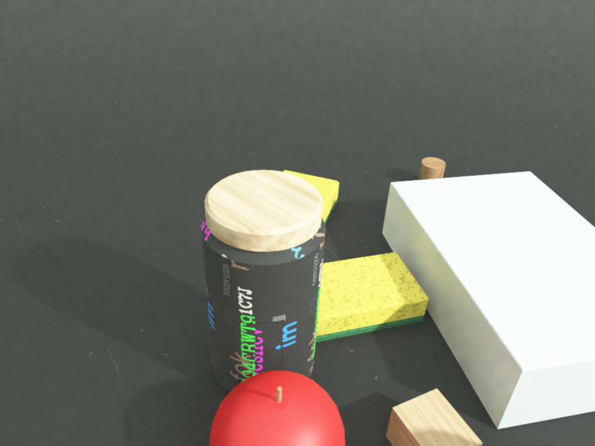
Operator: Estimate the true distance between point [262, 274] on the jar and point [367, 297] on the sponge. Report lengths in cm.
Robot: 14.6cm
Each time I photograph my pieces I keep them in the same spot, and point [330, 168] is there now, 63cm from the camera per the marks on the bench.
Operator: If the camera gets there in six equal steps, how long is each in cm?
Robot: 10.5cm
